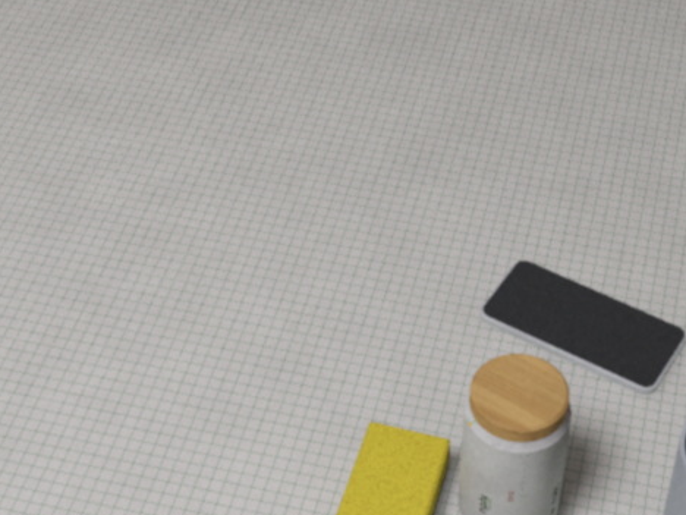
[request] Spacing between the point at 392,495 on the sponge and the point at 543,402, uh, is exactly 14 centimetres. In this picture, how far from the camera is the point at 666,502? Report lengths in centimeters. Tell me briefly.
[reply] That's 112.3 centimetres.
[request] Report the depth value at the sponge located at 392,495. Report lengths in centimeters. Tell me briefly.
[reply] The depth is 112 centimetres.
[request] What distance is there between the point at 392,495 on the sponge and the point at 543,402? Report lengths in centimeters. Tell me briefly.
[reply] Straight line: 14 centimetres.
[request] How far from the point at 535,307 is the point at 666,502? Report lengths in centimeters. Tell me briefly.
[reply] I get 20.9 centimetres.
